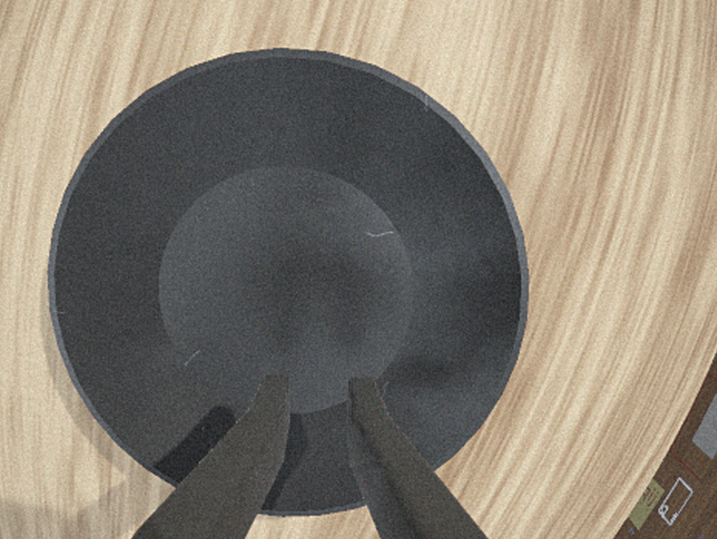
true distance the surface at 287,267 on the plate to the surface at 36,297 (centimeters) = 11
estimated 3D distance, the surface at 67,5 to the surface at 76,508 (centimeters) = 23.6
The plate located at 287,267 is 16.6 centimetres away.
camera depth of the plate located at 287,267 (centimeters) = 16.6
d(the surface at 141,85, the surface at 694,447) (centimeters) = 65.5
